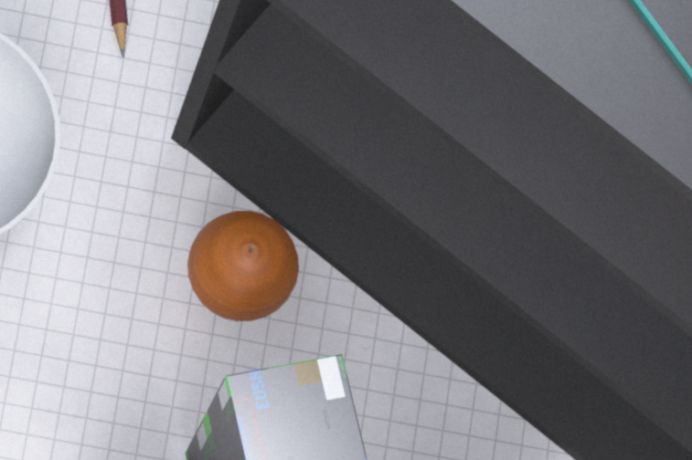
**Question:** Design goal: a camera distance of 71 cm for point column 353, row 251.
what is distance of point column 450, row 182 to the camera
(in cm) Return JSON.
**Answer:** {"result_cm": 180}

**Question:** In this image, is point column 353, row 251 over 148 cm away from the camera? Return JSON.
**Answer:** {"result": true}

